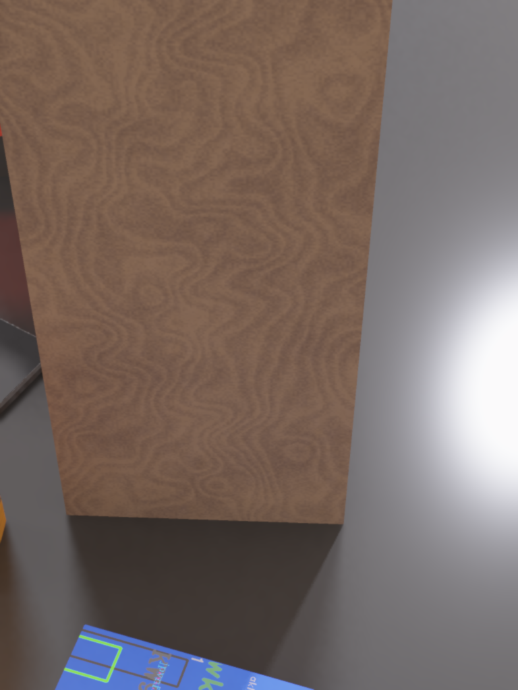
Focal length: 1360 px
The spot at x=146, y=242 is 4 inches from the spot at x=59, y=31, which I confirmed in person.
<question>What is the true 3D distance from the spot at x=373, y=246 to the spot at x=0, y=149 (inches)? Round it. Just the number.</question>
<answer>9</answer>
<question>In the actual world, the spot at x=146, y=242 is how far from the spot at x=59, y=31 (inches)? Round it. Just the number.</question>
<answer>4</answer>
